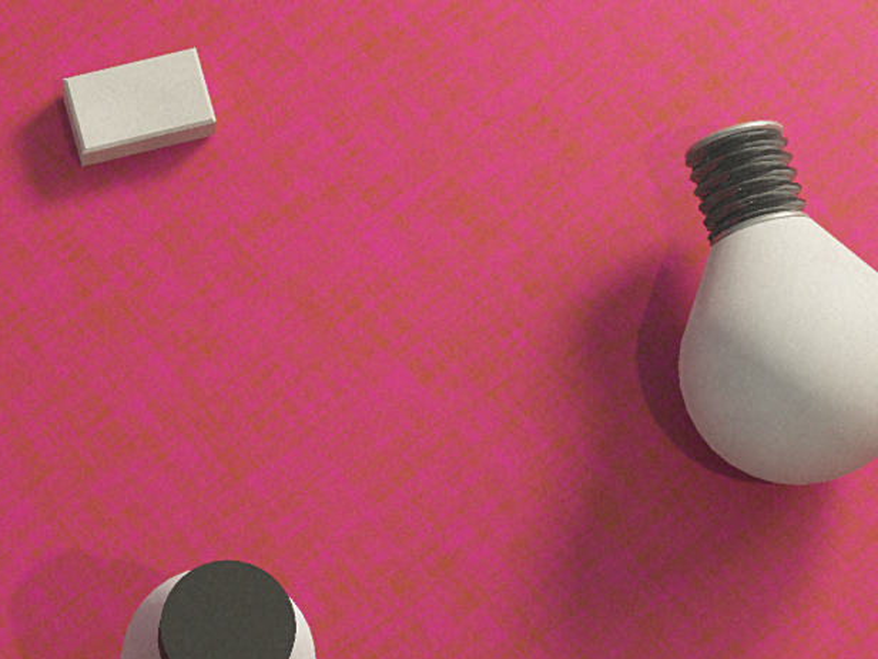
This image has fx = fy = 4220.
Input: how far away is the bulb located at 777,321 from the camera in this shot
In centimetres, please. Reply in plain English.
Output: Along the camera's viewing axis, the bulb located at 777,321 is 100.7 centimeters out.
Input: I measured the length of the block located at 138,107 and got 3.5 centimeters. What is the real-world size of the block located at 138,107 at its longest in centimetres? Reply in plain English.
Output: Along its longest axis, the block located at 138,107 measures 3.5 centimeters.
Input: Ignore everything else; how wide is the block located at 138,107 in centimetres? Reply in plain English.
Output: Measured across, the block located at 138,107 comes to 2.2 centimeters.
